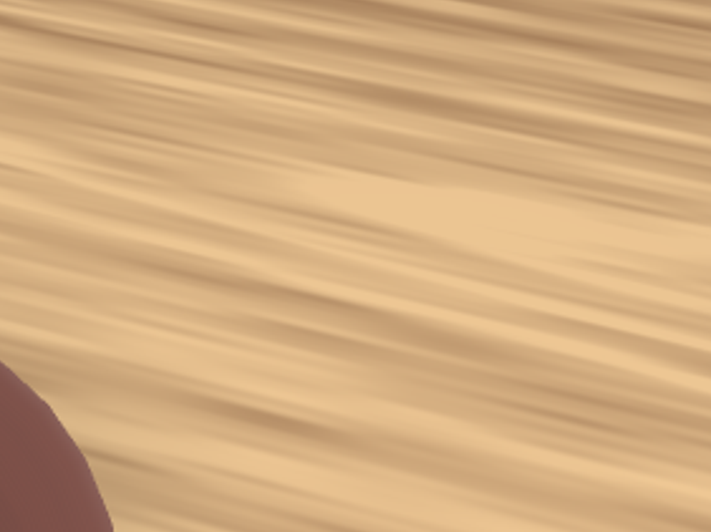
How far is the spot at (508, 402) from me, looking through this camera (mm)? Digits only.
220

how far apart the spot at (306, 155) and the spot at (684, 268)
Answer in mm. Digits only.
87

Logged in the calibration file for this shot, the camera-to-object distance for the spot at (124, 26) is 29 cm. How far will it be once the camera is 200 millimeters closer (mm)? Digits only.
90

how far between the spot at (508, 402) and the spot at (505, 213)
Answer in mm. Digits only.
46

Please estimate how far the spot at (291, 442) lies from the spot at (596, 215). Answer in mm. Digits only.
81

